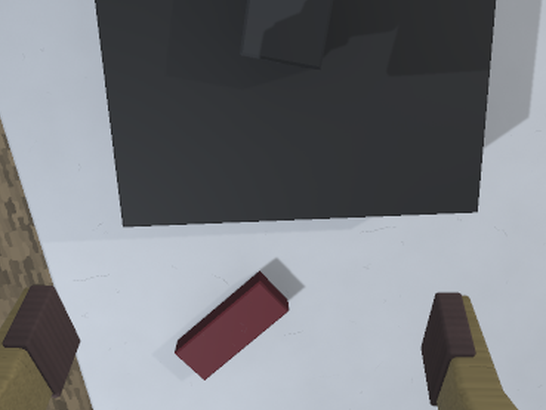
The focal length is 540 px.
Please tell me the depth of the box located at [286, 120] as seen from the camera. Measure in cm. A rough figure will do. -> Its depth is about 24 centimeters.
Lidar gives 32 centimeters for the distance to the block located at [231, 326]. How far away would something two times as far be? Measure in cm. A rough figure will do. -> Going by the figure you gave, it's 64 centimeters.
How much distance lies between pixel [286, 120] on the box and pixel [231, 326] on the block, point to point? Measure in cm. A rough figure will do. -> It comes to 14 centimeters.
